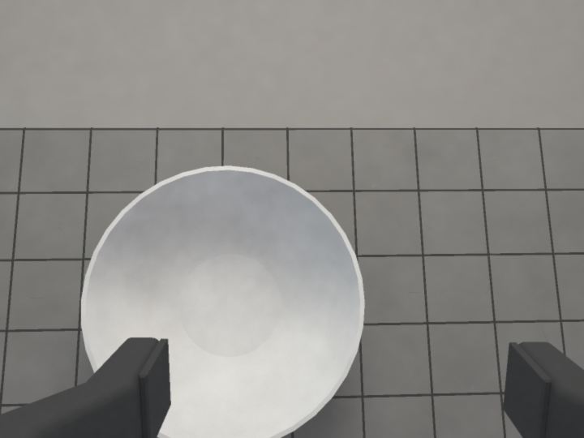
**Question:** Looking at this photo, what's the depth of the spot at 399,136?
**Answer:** Around 44.7 centimeters.

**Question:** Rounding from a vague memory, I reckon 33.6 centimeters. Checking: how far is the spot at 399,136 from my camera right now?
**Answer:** Around 44.7 centimeters.

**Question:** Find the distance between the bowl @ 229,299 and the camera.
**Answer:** Around 41 centimeters.

